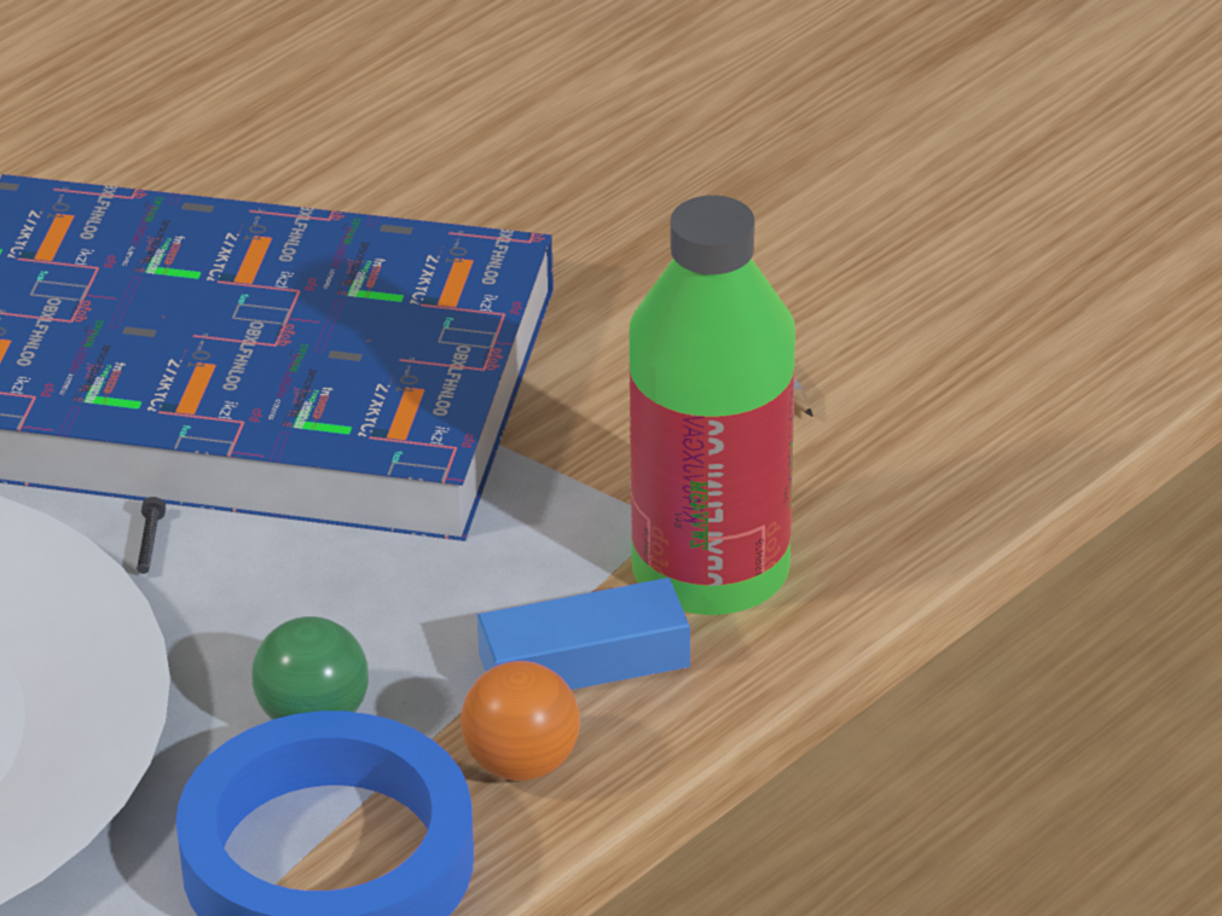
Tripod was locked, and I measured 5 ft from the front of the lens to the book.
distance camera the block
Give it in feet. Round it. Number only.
5
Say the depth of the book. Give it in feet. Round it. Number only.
5
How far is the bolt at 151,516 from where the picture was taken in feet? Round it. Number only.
5
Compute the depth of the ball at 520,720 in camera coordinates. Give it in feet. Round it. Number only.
4
